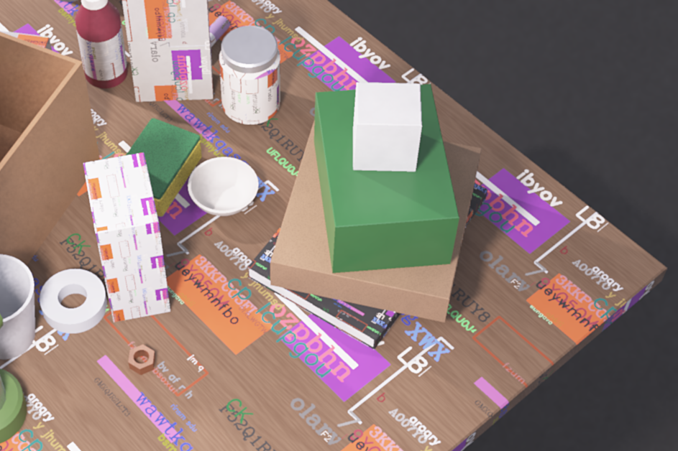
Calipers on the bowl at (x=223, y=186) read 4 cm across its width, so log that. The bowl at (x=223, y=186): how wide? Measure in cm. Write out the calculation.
Actual size ≈ 4.0 cm (as stated)
No estimate is needed, so the answer is 4.0 cm.
